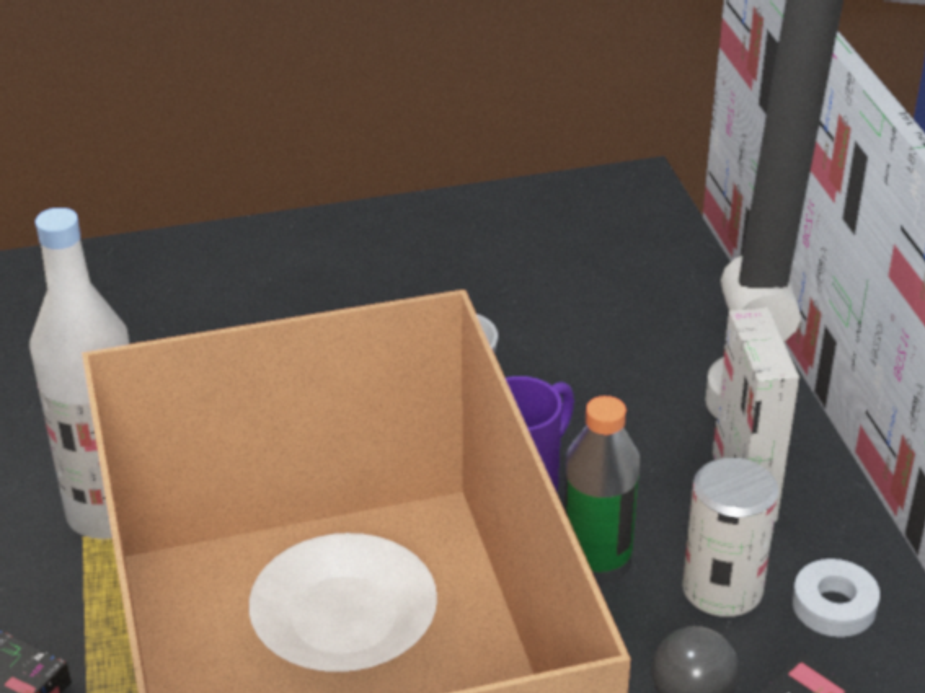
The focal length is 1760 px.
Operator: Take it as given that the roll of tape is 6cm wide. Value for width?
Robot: 6cm.
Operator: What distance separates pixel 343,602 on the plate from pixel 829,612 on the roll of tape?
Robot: Approximately 34cm.
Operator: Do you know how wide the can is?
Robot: Approximately 5cm.
